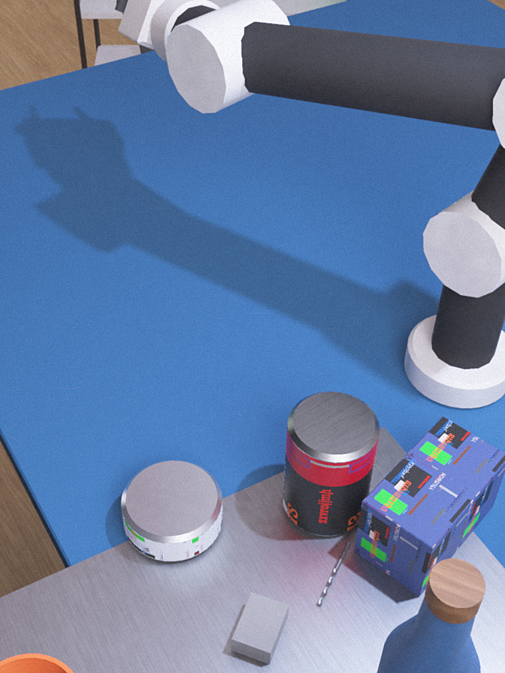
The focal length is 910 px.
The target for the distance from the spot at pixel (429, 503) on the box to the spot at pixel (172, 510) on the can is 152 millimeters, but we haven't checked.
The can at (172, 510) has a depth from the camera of 752 millimeters.
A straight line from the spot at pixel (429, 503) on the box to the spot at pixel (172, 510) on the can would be 210 millimeters long.
